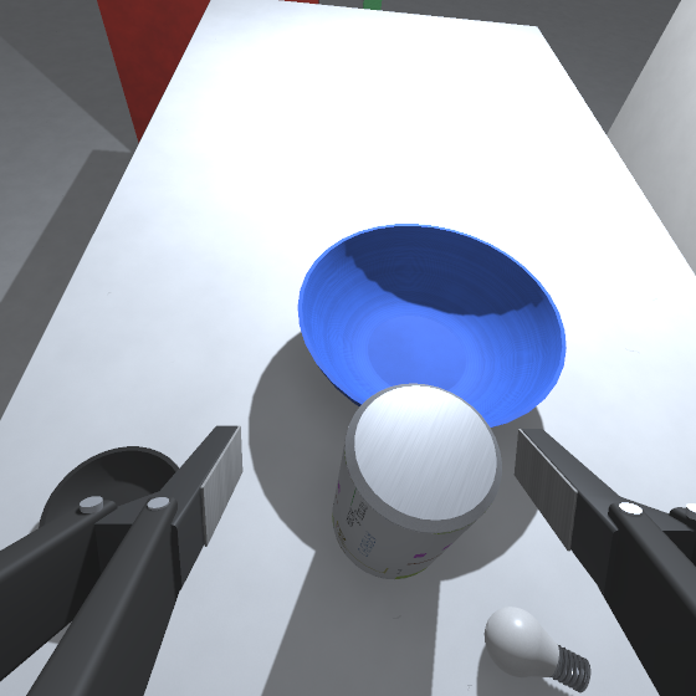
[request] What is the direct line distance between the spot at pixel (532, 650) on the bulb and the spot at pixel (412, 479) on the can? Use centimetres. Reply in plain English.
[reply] The distance is about 12.2cm.
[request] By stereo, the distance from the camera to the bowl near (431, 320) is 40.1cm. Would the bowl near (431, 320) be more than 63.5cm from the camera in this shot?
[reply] No
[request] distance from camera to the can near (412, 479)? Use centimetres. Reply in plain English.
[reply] 20.3cm from the camera.
